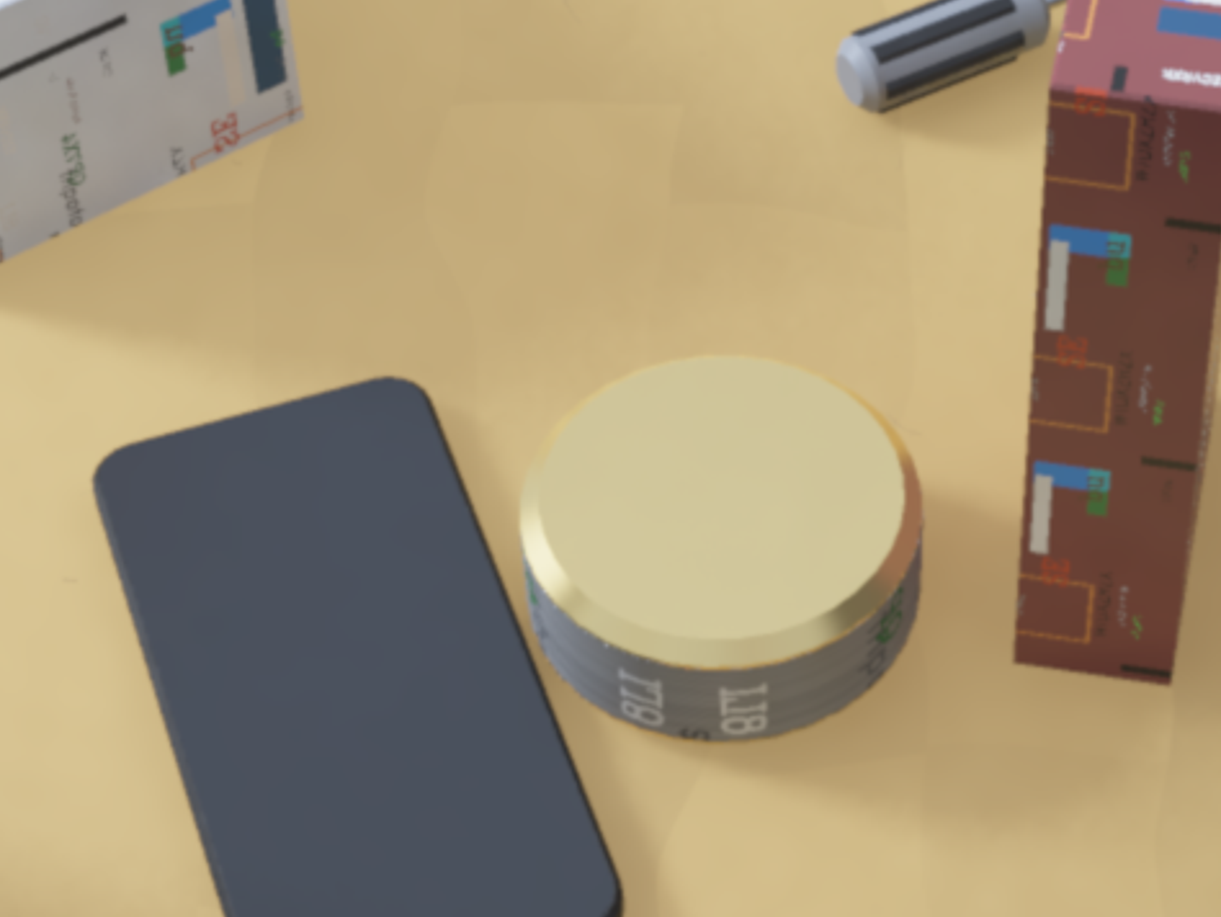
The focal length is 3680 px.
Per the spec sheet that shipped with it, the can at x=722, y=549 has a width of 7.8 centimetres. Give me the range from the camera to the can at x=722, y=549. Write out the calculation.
Physical size: about 7.8 cm (as stated)
Edges: (524, 549), (920, 549)
Size in pixels = 920 - 524 = 396 px
Distance from the camera = focal length * physical size / size in pixels = 3680 * 7.8 / 396 = 72.5 cm
